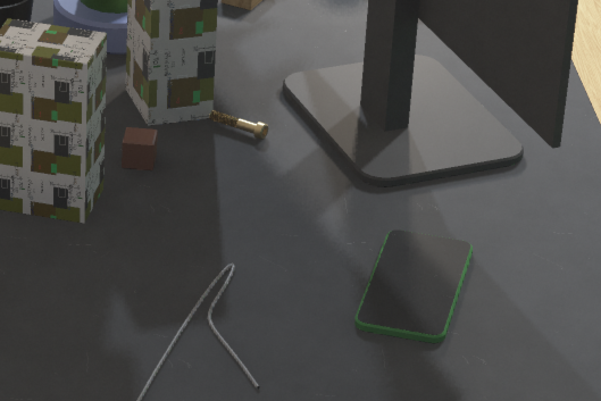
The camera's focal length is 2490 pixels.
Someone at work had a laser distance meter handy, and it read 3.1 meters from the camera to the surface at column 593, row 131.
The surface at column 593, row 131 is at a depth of 3.1 meters.
